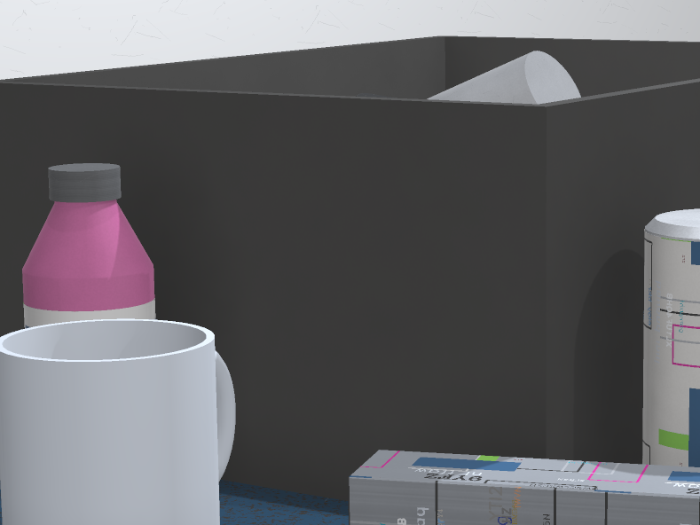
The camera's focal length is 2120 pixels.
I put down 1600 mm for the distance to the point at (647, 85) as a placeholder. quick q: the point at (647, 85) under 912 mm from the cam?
No

